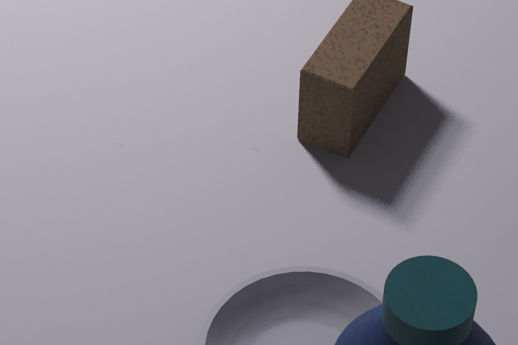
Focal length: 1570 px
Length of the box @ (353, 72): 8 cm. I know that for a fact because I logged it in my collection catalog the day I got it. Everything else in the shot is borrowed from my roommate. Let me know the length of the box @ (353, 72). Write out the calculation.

True size = 8.0 cm (your figure)
No estimate is needed, so the answer is 8.0 cm.
